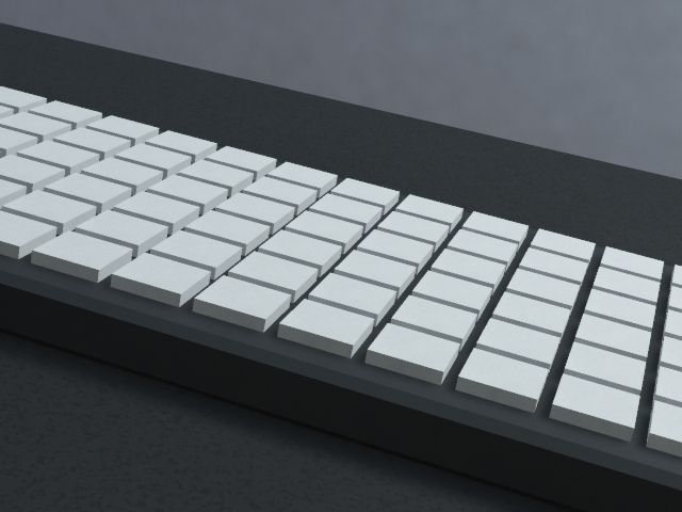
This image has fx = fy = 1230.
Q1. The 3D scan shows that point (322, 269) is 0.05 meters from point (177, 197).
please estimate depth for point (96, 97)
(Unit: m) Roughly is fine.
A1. 0.46

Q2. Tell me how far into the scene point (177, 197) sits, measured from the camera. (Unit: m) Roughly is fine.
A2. 0.32

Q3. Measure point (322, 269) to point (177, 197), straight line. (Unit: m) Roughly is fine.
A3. 0.05

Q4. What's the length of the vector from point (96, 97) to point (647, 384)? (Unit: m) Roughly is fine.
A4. 0.27

